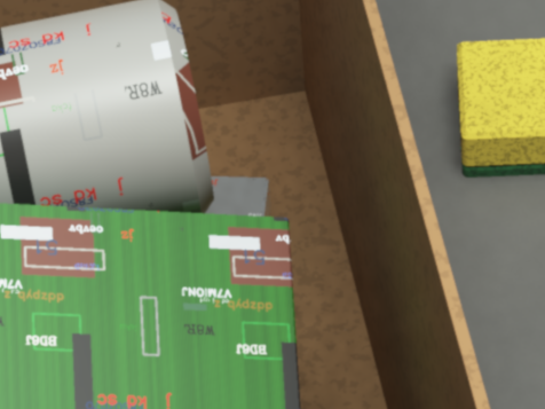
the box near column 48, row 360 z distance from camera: 1.36 m
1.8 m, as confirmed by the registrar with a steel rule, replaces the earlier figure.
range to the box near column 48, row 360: 1.8 m
